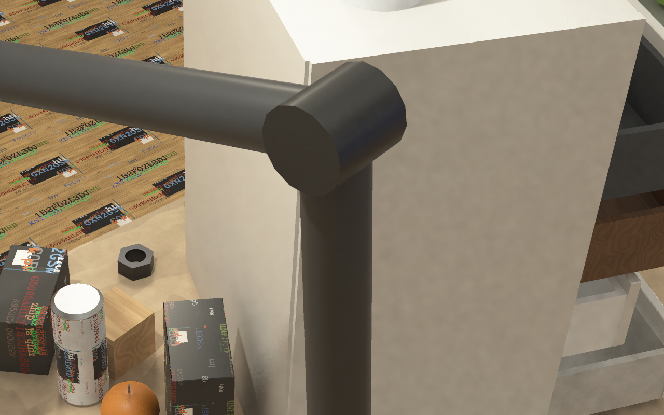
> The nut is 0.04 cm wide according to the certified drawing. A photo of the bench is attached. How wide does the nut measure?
It looks closer to 0.04m, so I'd double-check that 0.04 cm.
